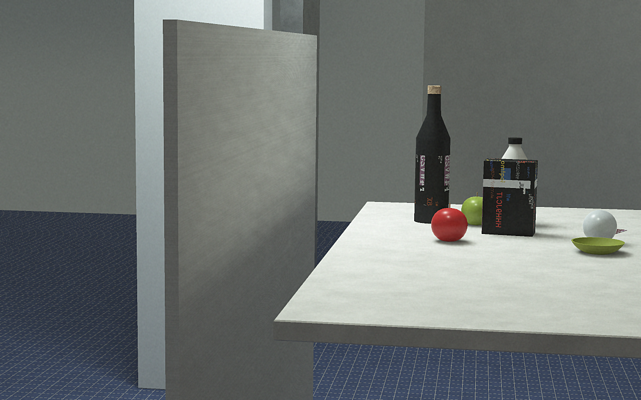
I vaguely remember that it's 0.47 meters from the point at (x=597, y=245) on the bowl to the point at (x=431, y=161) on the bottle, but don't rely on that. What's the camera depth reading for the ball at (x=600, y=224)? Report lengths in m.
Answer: Seen from the camera, the ball at (x=600, y=224) lies at a depth of 2.16 meters.
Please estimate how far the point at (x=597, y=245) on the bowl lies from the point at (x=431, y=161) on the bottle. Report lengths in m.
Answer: Between the point at (x=597, y=245) on the bowl and the point at (x=431, y=161) on the bottle, the distance is 0.44 meters.
